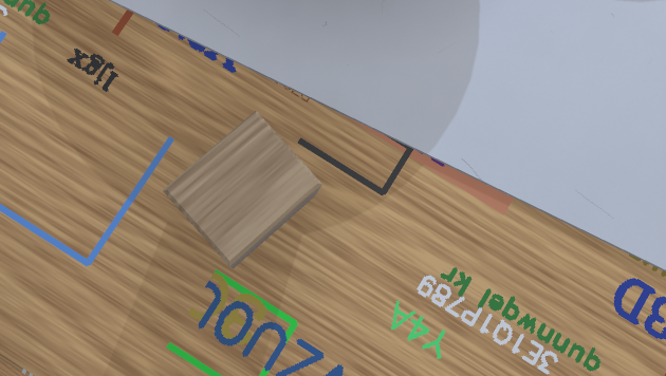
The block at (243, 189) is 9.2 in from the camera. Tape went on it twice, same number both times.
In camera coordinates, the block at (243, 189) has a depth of 9.2 in.
